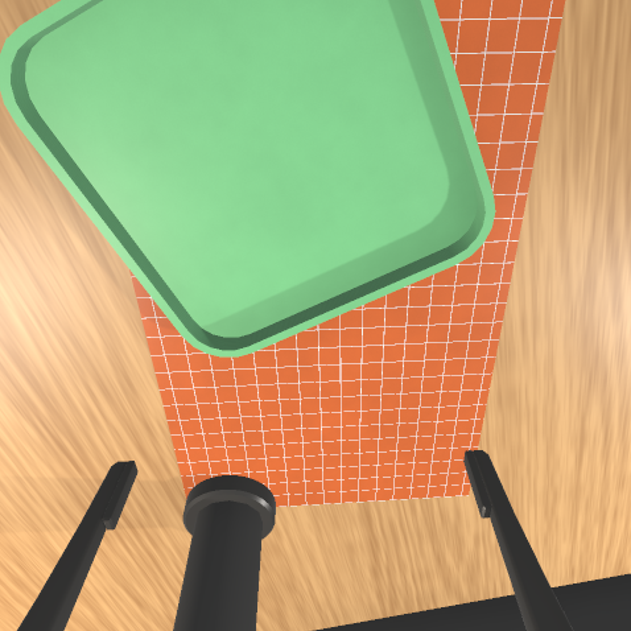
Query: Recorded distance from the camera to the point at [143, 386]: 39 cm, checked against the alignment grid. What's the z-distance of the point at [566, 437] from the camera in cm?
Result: 43.7
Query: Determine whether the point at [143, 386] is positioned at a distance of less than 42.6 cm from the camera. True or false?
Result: true
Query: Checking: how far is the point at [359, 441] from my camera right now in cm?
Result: 42.9
